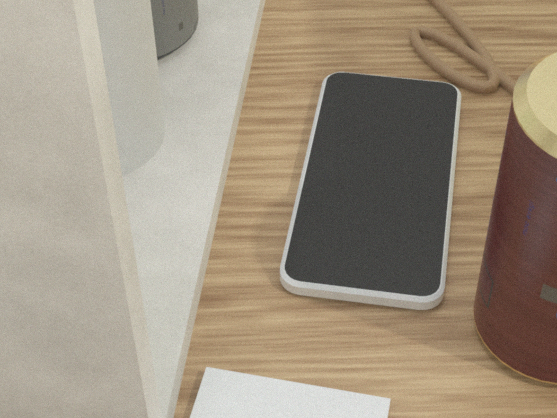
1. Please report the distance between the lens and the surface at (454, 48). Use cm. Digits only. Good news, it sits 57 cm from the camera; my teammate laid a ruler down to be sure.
57
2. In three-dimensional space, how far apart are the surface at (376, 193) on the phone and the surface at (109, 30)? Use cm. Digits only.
14.1
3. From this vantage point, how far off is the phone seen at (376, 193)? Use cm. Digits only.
48.8
